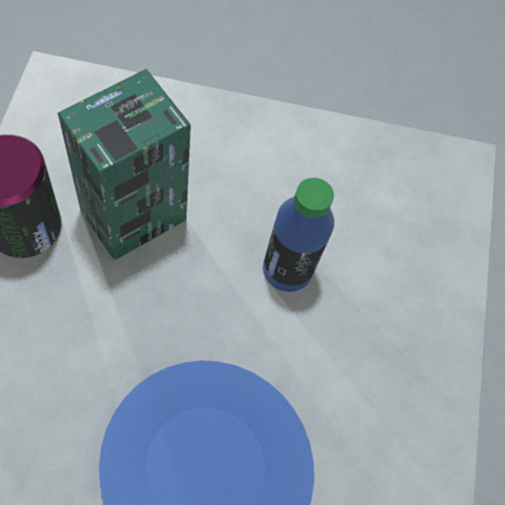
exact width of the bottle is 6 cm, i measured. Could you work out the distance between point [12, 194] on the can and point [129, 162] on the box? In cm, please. 14 cm
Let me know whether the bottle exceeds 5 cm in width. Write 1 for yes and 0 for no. 1
